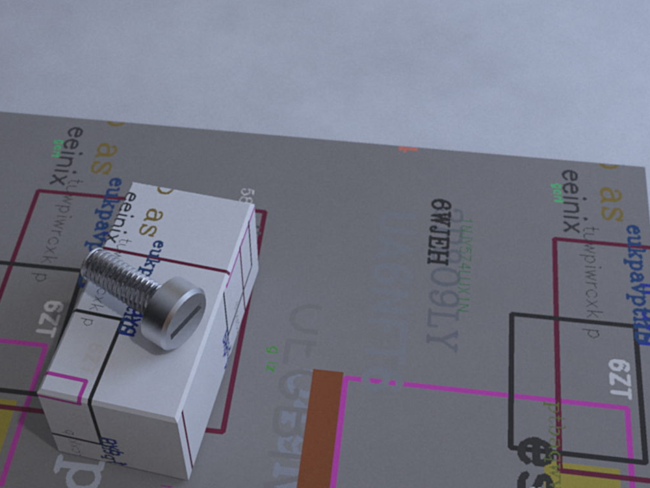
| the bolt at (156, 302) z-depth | 0.227 m |
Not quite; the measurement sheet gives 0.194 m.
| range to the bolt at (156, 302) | 0.194 m |
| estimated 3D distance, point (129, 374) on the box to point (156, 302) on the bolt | 0.016 m |
